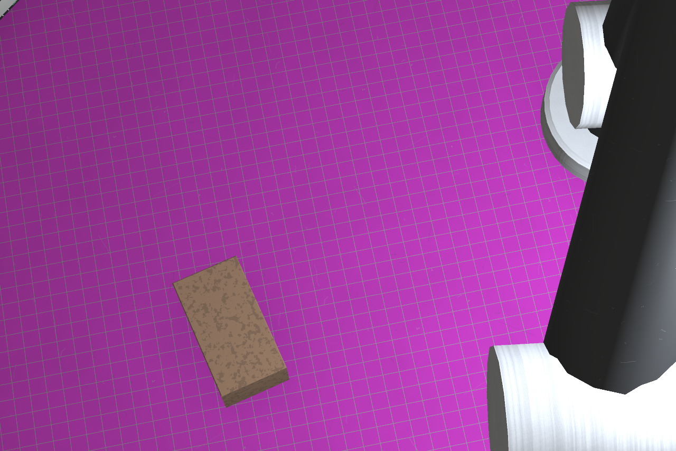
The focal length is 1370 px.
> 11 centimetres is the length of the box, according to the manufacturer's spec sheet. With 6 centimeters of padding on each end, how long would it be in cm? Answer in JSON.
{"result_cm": 23}
